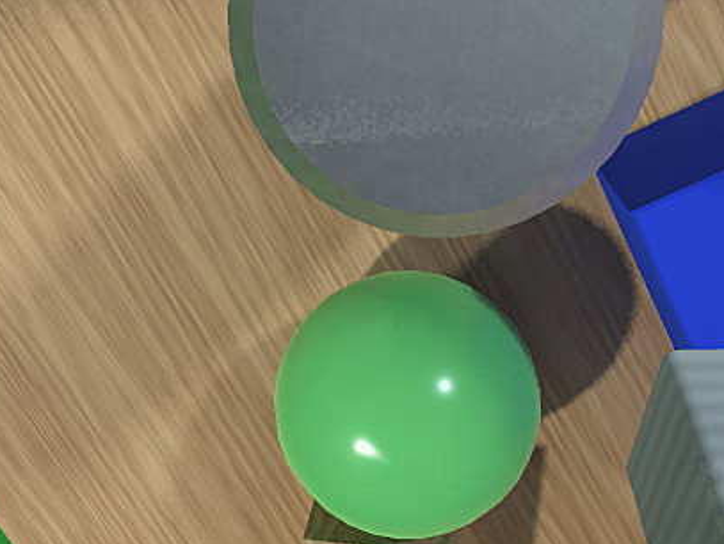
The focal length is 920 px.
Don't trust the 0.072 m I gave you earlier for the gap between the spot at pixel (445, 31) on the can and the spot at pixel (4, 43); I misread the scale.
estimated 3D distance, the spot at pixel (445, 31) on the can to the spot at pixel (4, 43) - 0.182 m.
